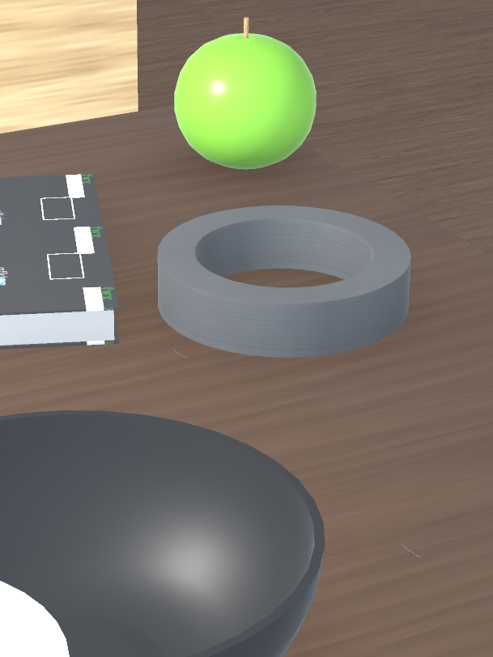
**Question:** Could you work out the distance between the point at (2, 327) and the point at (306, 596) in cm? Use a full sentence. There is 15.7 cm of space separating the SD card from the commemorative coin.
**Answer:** The segment joining the point at (2, 327) and the point at (306, 596) has a length of 28.6 cm.

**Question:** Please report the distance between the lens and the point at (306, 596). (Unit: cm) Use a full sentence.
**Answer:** The depth of the point at (306, 596) is 53.7 cm.

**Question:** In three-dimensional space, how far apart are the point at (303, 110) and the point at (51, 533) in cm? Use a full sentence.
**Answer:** The Euclidean distance from the point at (303, 110) to the point at (51, 533) measures 38.6 cm.

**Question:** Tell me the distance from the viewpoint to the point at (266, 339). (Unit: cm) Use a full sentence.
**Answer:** The distance between the lens and the point at (266, 339) is 78.4 cm.

